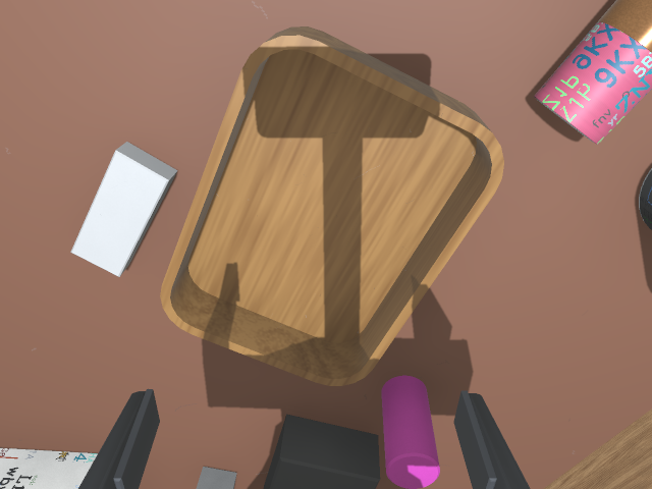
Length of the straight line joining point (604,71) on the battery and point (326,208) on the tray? 130 mm
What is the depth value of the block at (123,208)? 245 mm
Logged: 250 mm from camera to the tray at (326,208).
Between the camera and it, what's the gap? 250 mm
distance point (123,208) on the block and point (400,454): 184 mm
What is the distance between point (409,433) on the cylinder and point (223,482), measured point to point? 153 mm
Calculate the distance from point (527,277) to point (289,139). 144 mm
